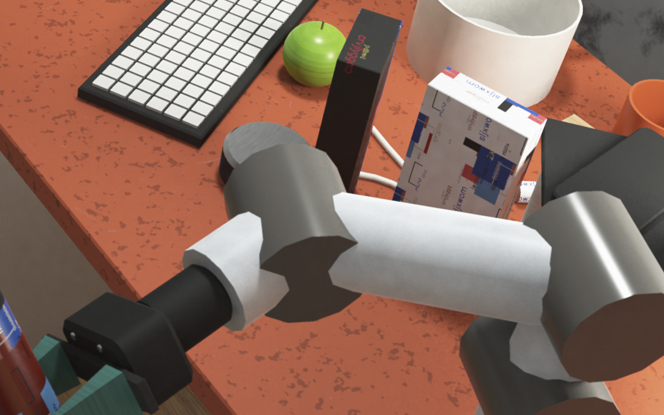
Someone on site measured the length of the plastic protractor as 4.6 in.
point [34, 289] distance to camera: 78.4 in
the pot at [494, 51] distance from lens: 52.4 in
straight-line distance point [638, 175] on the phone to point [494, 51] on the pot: 12.3 in
